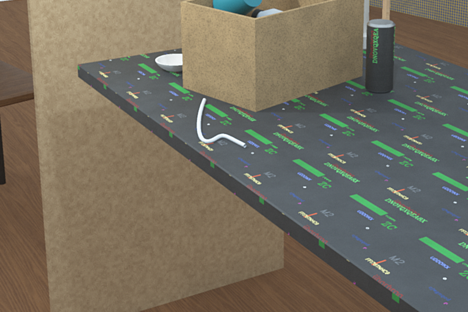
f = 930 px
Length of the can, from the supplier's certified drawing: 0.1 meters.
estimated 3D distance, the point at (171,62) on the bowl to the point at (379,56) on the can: 0.33 meters
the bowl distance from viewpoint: 1.38 meters
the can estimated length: 0.1 meters
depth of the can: 1.24 meters
